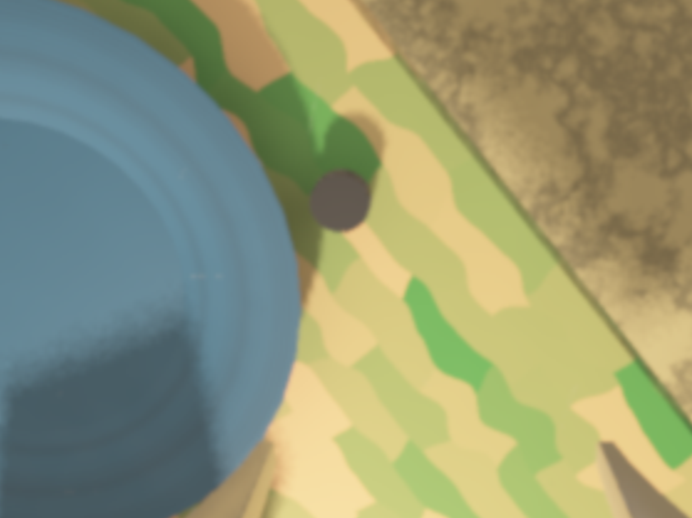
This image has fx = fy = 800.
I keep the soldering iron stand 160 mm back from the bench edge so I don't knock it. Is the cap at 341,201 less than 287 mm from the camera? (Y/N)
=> N
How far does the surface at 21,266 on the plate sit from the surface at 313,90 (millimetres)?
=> 158 mm
